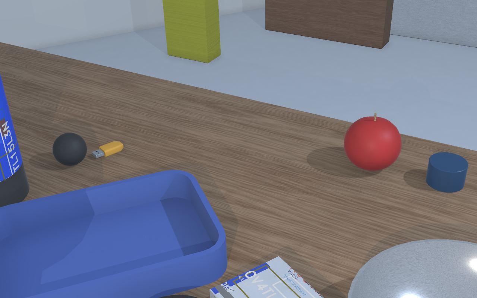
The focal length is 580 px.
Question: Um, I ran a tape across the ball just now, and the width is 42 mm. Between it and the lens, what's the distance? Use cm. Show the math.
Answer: Real size = 4.2 cm, as given
Edges: (52, 149), (87, 149)
Apparent size = 87 - 52 = 35 px
Distance from the camera = focal length × real size / apparent size = 580 × 4.2 / 35 = 69.6 cm
